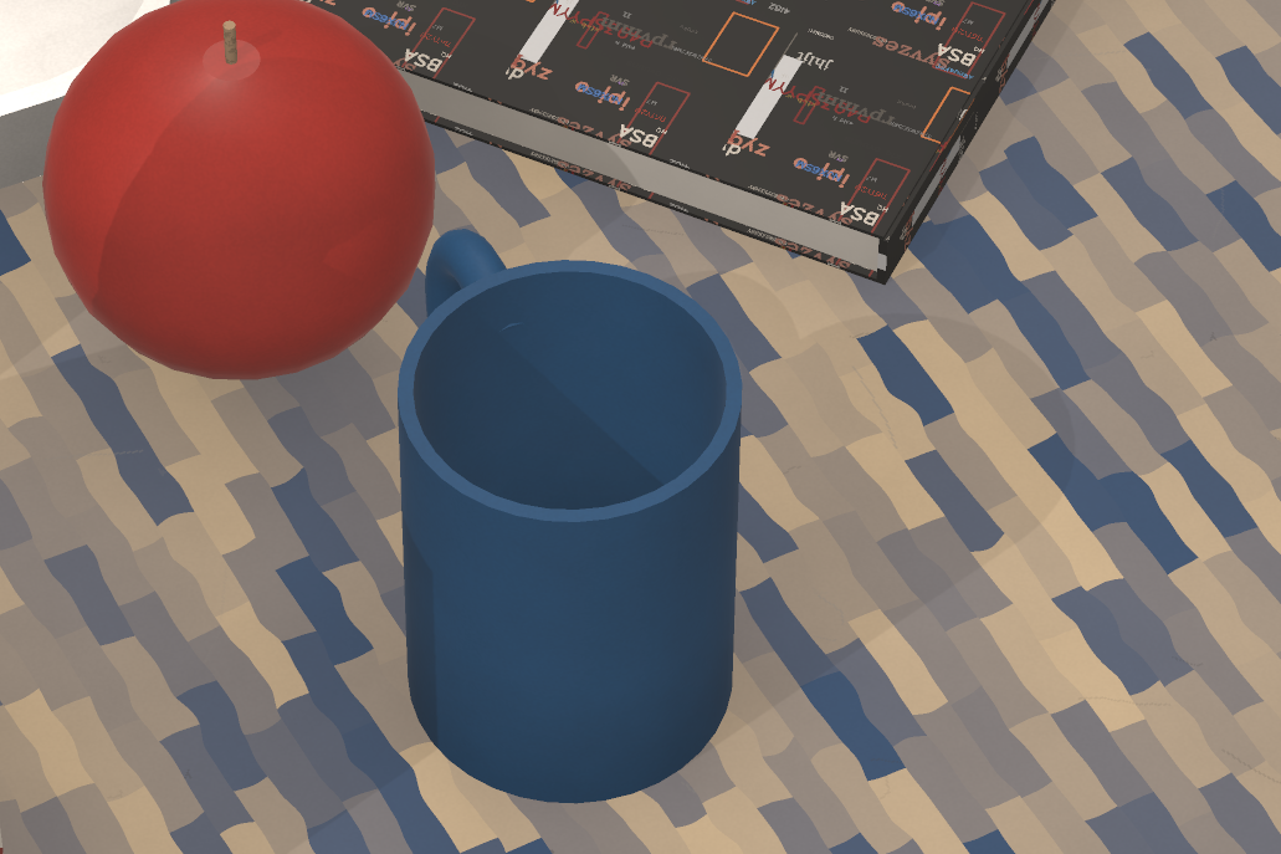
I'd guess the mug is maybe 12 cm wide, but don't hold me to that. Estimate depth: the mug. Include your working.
Actual span ≈ 6.5 cm
Opposite edges: (401, 512), (738, 523)
Span in pixels = sqrt((738 - 401)^2 + (523 - 512)^2) = 337 px
Focal length ≈ 5720 px
Depth = focal length * actual span / span in pixels = 5720 * 6.5 / 337 = 110.3 cm
